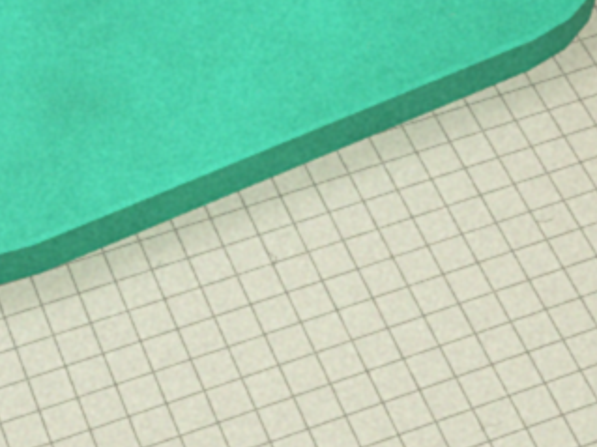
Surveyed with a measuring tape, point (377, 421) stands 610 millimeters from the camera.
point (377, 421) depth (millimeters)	610
